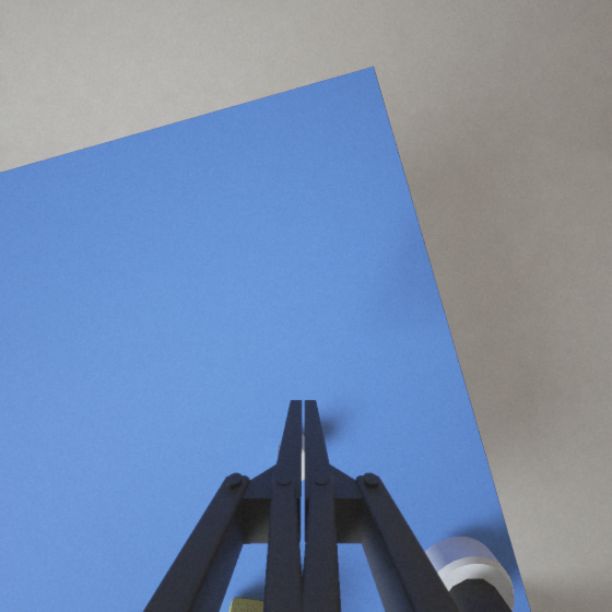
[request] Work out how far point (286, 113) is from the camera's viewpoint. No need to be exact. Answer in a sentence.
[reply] The scene depth at point (286, 113) is 19 cm.
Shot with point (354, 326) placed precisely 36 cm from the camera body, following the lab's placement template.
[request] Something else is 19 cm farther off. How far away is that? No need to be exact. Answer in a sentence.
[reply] That comes to 55 cm.
